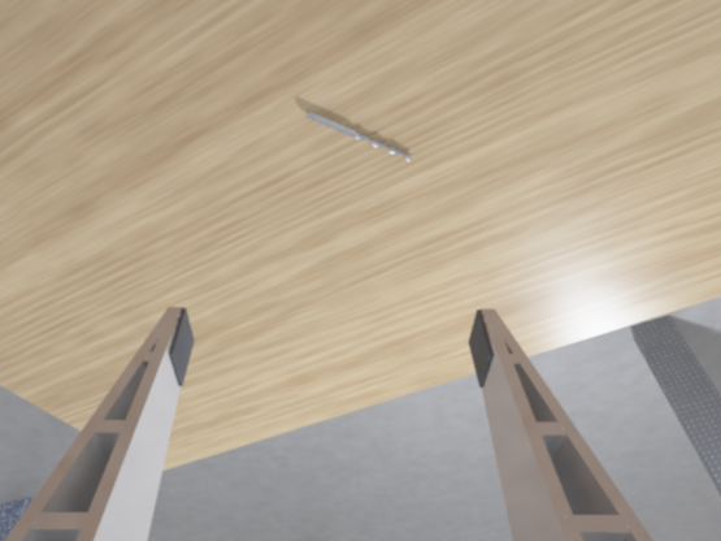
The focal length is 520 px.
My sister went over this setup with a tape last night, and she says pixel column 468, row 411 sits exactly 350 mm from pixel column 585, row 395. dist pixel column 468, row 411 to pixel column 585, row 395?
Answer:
It's 350 mm, as stated.
